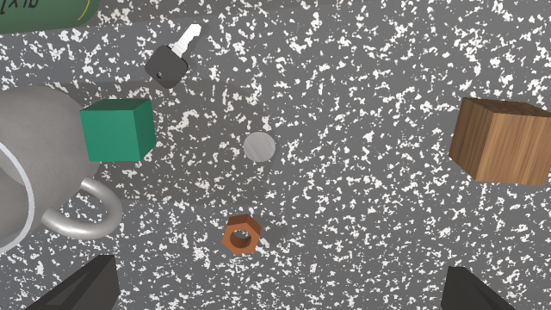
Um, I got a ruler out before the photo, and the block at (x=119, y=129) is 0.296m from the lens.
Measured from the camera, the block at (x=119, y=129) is 0.296m away.
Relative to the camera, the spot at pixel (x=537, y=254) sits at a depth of 0.371m.
